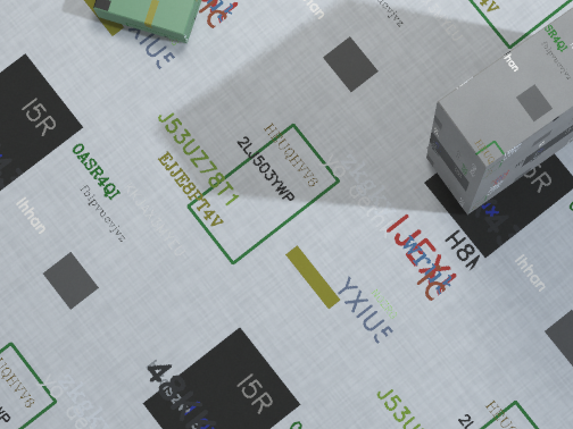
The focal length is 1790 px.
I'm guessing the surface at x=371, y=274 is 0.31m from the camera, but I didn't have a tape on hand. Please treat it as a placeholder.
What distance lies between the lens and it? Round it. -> 1.33m
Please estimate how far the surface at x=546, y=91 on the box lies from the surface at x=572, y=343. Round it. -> 0.26m
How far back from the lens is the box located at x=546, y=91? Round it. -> 1.13m
